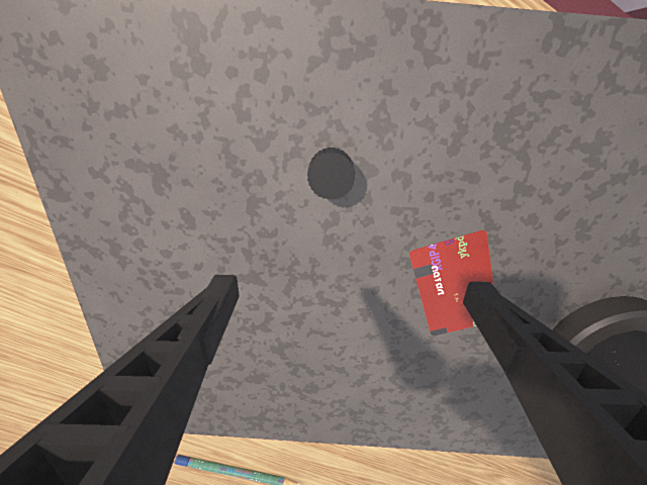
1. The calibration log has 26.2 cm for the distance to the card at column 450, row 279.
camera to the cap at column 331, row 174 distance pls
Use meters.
0.205 meters from the camera.
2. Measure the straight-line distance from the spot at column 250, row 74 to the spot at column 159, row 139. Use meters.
It comes to 0.08 meters.
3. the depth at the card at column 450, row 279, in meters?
From what you told me, 0.262 meters.
